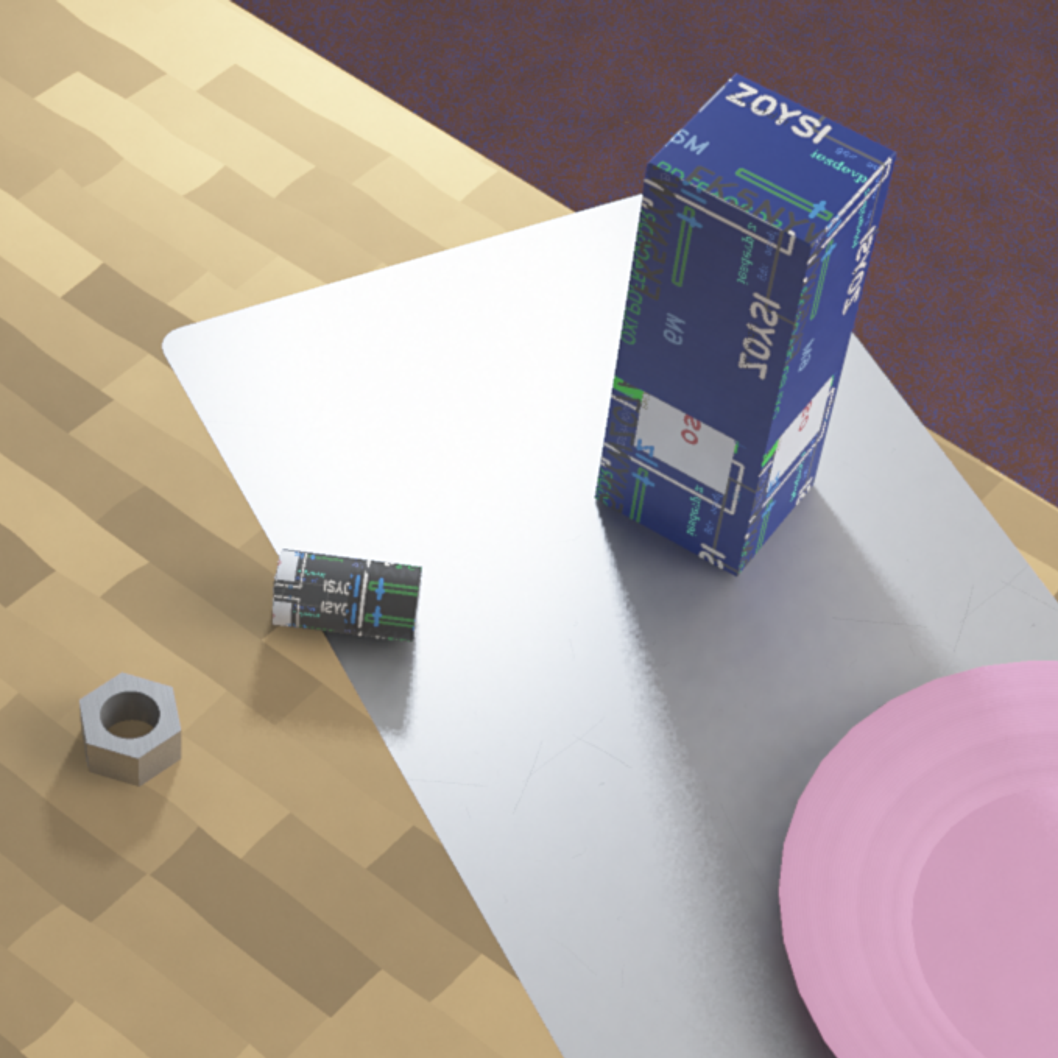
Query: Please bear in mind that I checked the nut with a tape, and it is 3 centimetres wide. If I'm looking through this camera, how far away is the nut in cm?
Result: About 90 centimetres
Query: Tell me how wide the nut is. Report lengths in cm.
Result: 3 centimetres
